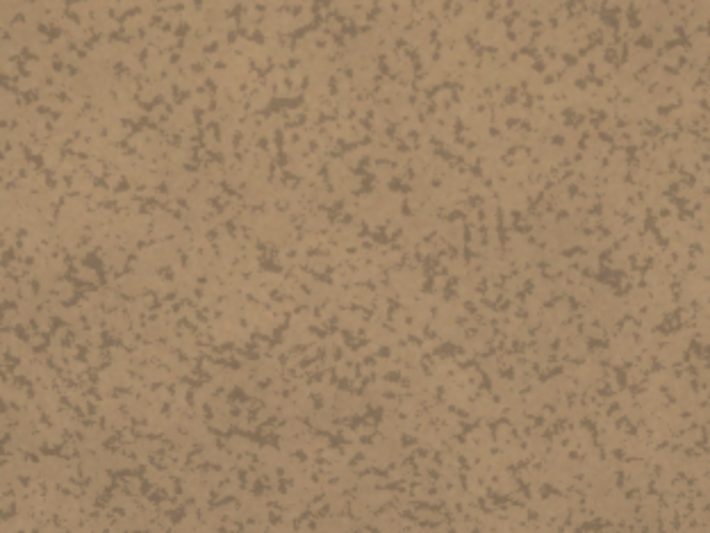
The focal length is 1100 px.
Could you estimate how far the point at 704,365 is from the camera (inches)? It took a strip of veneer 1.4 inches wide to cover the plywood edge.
7.5 inches
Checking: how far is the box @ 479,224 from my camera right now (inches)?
7.3 inches
